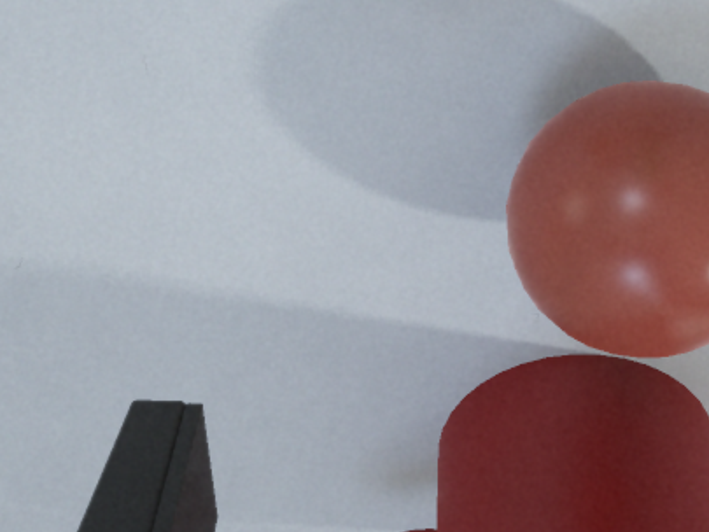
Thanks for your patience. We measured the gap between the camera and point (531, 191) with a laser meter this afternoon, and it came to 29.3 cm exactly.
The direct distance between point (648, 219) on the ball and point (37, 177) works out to 20.4 cm.
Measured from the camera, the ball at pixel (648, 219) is 27.1 cm away.
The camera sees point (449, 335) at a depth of 39.5 cm.
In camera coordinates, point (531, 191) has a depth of 29.3 cm.
